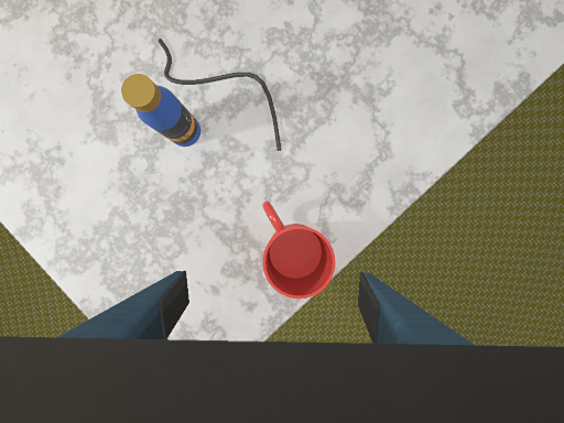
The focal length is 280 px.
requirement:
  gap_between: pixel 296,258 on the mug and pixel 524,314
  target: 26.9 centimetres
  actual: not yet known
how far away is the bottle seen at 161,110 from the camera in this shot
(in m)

0.271m

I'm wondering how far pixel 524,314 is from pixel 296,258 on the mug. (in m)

1.059m

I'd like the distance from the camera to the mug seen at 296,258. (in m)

0.362m

